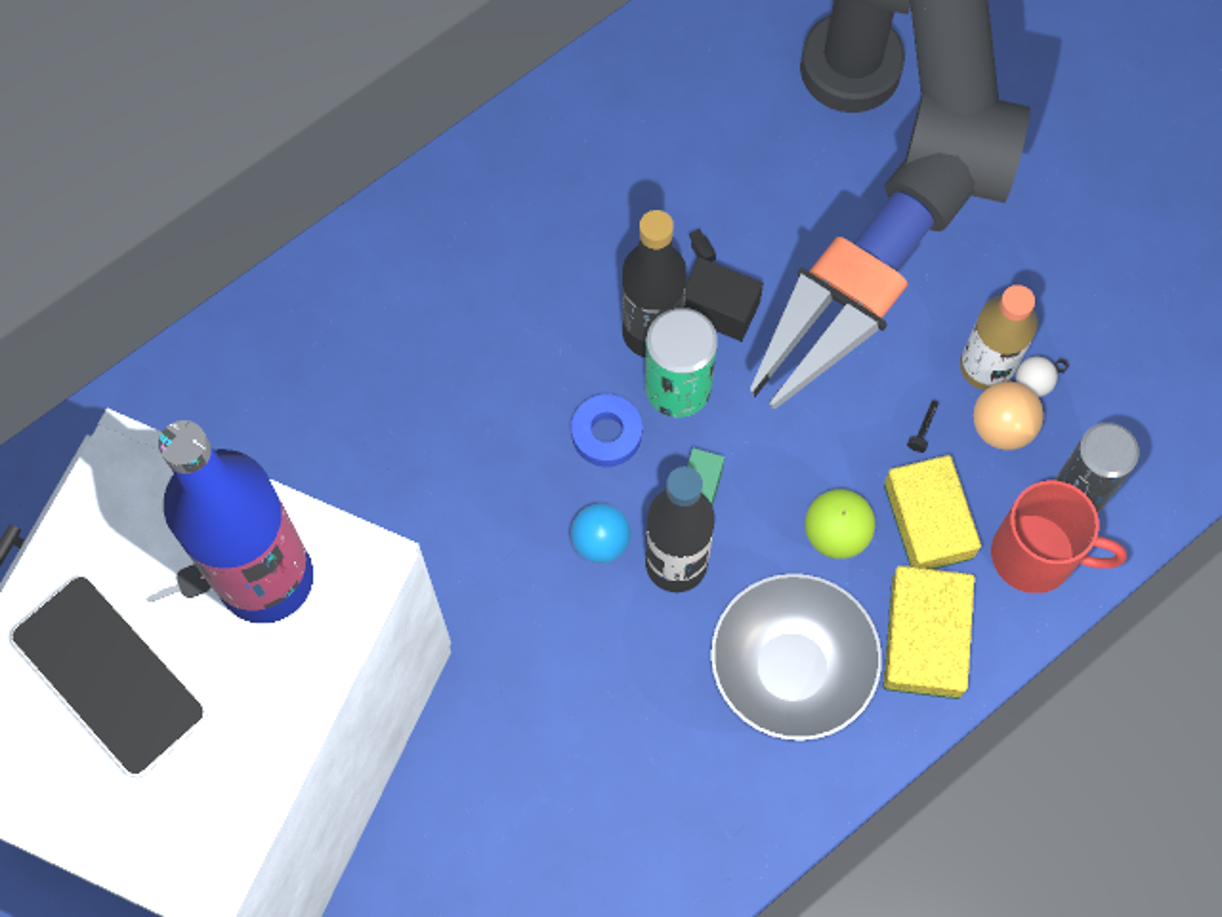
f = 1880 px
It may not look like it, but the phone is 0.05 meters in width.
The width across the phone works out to 0.05 meters.
